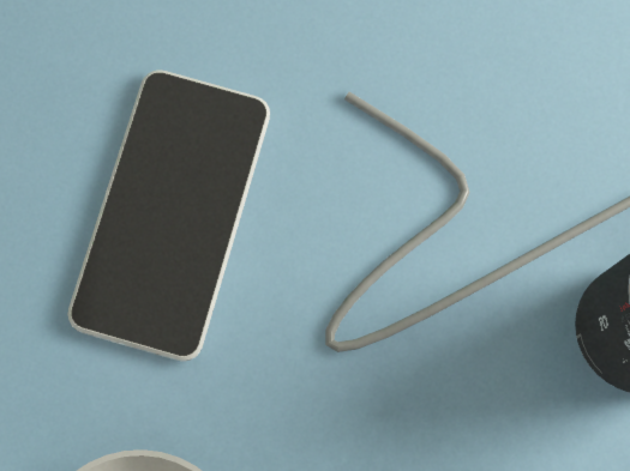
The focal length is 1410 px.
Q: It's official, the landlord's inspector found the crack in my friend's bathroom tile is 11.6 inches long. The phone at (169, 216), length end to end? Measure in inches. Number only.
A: 6.3
